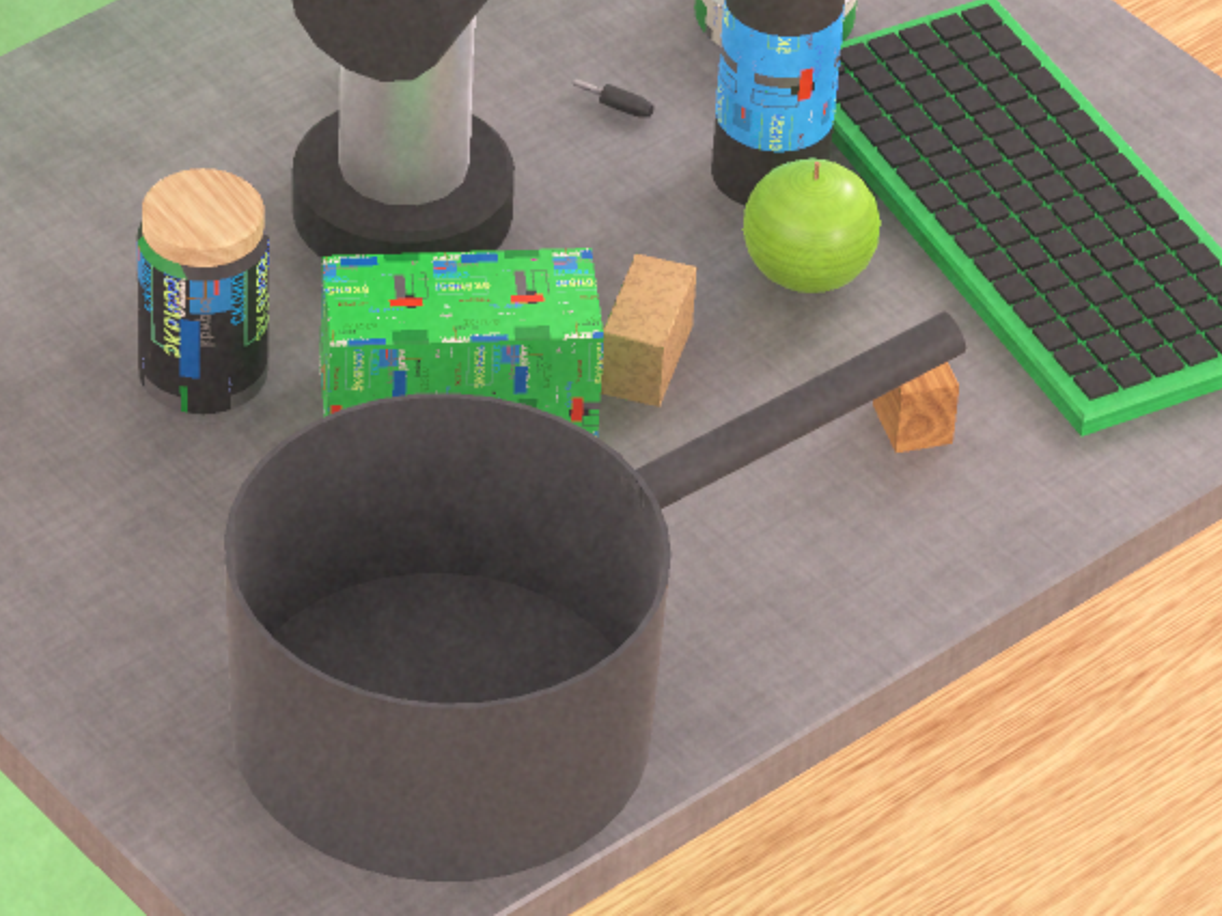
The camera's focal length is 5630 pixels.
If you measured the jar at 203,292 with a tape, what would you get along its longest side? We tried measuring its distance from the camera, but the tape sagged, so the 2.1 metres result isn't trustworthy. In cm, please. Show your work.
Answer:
Distance from the camera ≈ 271.8 cm
Edge pixels: (203, 169), (203, 412)
Apparent size = 412 − 169 = 243 px
True size = distance from the camera × apparent size / focal length = 271.8 × 243 / 5630 = 11.7 cm
